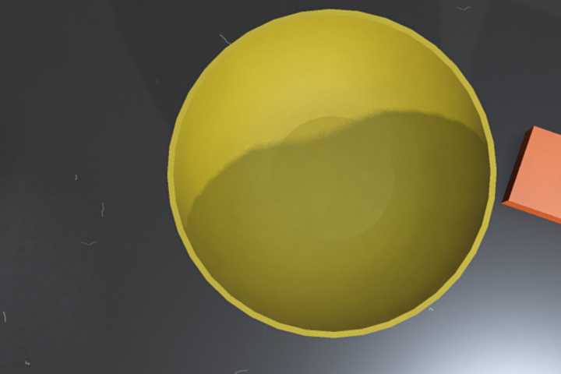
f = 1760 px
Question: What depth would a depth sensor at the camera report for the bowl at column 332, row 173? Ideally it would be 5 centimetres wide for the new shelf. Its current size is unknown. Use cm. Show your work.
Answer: Real size: about 16.7 cm
Edge pixels: (173, 133), (490, 213)
Size in the image = sqrt((490 - 173)^2 + (213 - 133)^2) = 327 px
Distance = focal length * real size / size in the image = 1760 * 16.7 / 327 = 89.9 cm
